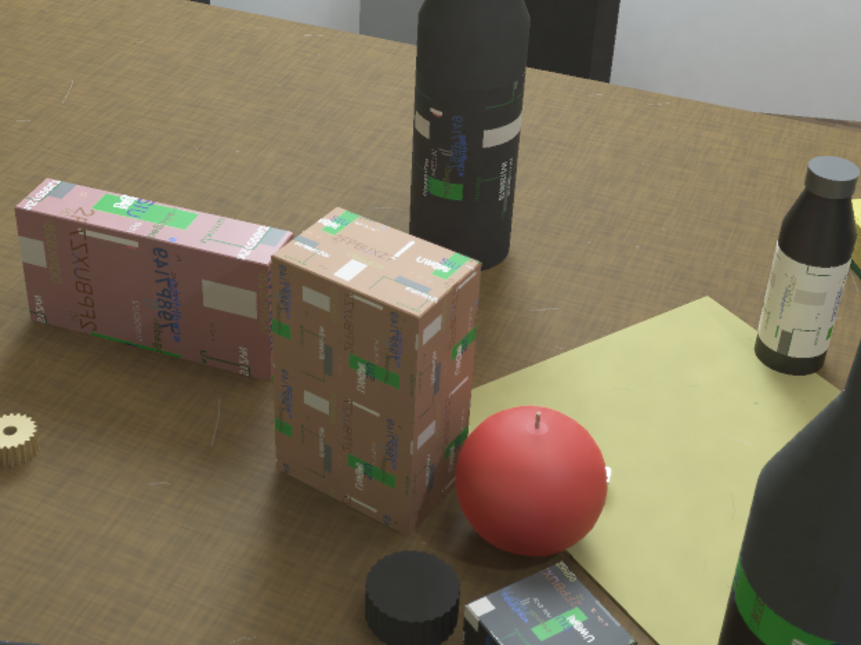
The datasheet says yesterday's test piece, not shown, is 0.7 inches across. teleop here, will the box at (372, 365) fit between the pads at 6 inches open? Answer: yep
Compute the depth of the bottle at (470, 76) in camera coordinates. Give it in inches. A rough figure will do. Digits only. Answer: 36
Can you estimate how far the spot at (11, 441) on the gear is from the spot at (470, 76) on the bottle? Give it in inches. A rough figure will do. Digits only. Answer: 15
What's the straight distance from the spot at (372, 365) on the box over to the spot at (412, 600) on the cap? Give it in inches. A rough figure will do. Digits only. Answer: 5
